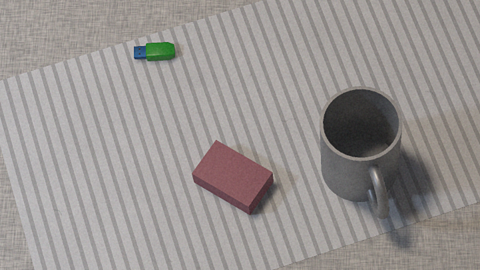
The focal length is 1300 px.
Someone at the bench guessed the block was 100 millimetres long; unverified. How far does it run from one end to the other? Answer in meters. Around 0.065 m
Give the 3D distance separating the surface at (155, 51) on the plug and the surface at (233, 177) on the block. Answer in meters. Around 0.157 m
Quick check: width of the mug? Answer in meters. Around 0.069 m
